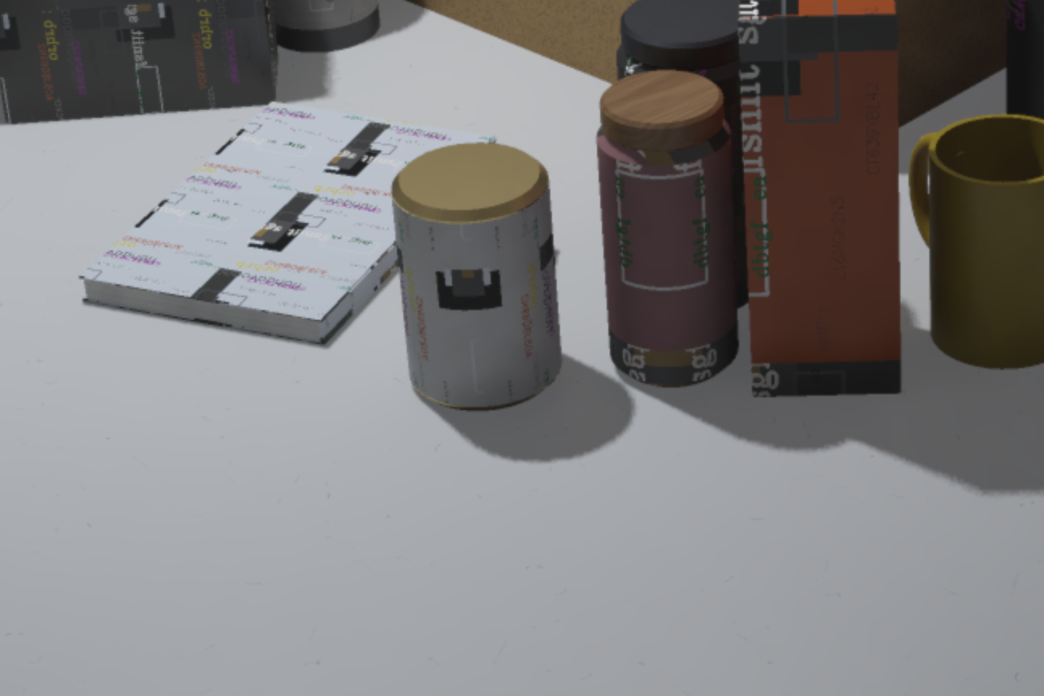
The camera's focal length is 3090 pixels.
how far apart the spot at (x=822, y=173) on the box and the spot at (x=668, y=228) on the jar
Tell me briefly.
0.08 metres or so.
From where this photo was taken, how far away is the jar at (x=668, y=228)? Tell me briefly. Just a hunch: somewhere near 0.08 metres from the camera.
The jar at (x=668, y=228) sits about 1.44 metres away.
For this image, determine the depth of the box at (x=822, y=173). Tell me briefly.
Maybe 1.42 metres.
